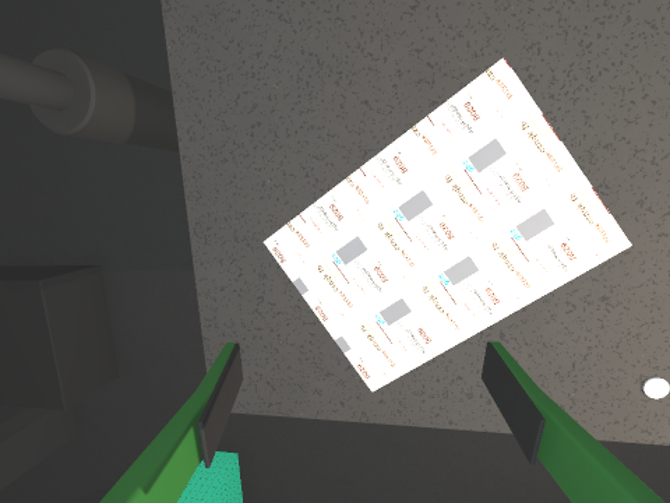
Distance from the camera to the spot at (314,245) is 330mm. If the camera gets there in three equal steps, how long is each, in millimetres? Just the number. 110
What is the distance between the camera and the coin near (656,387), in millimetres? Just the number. 287
